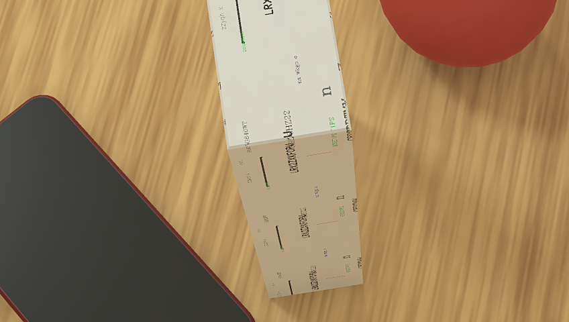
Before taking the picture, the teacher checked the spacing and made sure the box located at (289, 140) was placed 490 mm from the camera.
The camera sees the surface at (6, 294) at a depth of 650 mm.
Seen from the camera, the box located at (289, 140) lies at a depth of 490 mm.
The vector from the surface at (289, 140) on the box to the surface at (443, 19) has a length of 162 mm.
